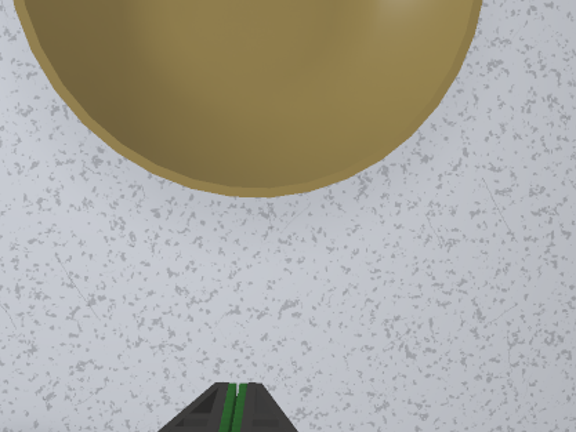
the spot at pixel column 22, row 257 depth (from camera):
0.16 metres
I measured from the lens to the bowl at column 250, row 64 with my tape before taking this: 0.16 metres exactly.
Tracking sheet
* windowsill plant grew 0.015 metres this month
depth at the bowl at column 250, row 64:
0.16 metres
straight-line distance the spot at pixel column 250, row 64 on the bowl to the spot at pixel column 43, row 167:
0.08 metres
